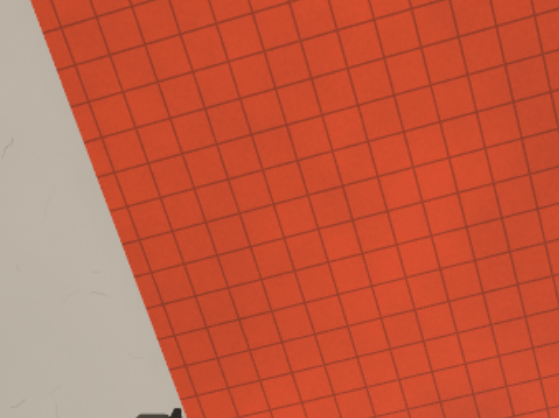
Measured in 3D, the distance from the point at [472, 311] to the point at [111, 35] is 10.1cm.
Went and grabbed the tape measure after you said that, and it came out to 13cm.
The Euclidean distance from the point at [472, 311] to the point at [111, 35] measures 13cm.
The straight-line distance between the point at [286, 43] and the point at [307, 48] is 0.6cm.
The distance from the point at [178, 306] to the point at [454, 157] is 9.4cm.
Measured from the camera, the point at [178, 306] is 23.2cm away.
